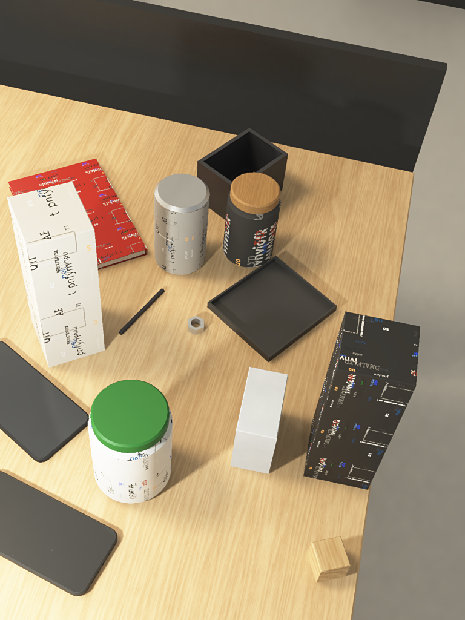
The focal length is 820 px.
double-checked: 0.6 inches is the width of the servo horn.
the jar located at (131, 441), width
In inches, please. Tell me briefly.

Width-wise, the jar located at (131, 441) comes in at 3.1 inches.

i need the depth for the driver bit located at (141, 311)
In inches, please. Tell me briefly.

The range from the camera to the driver bit located at (141, 311) is 39.7 inches.

